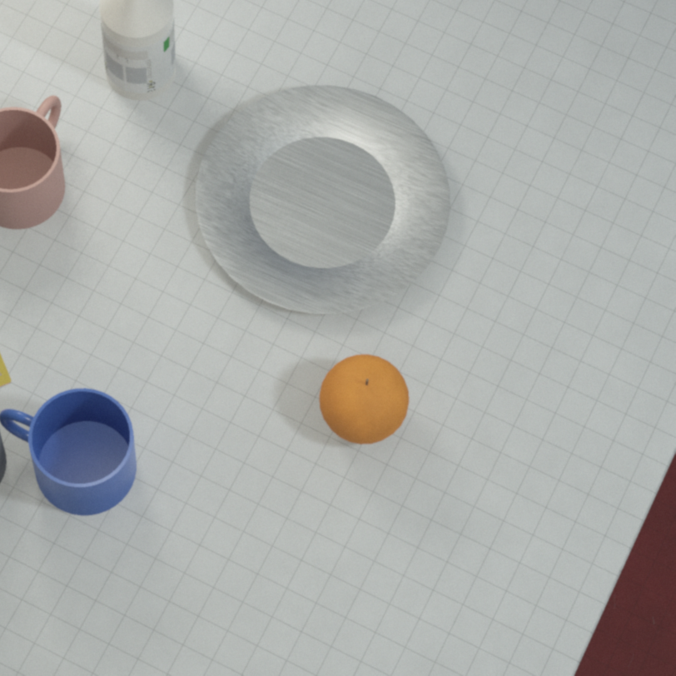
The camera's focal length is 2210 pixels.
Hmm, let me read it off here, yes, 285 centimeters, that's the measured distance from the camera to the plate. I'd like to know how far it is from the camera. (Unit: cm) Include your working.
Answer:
Depth ≈ 285.0 cm (as stated)
Answer: 285.0 cm
